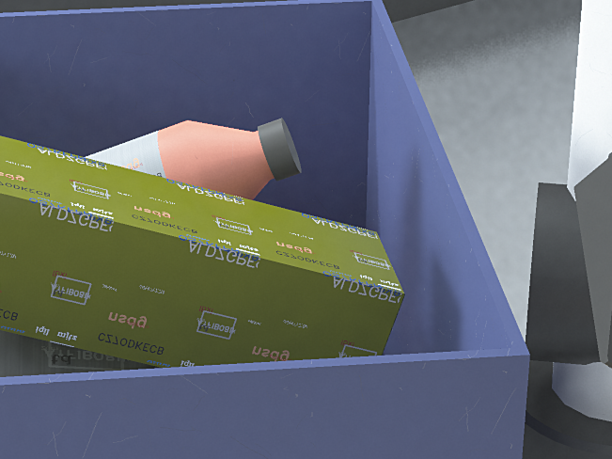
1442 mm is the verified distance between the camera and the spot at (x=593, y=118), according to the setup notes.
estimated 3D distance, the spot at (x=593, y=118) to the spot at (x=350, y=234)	236 mm
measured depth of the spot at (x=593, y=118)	1442 mm
